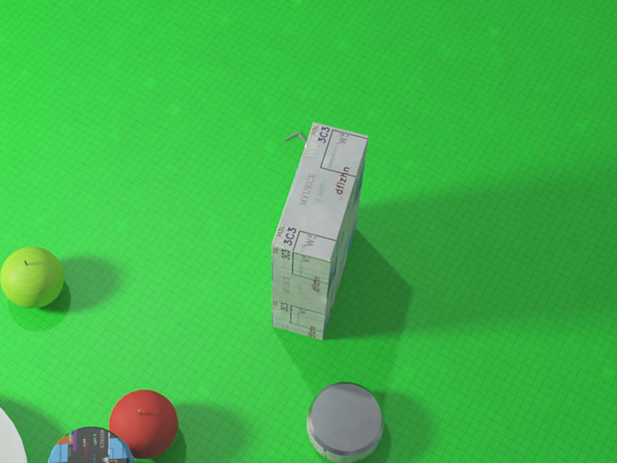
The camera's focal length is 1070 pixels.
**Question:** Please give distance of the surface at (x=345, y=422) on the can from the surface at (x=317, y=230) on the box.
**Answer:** Around 228 mm.

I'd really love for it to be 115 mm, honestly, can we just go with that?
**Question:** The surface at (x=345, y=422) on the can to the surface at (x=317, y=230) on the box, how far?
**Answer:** Estimated: 228 mm.

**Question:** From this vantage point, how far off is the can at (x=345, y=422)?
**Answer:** That's 1174 mm.

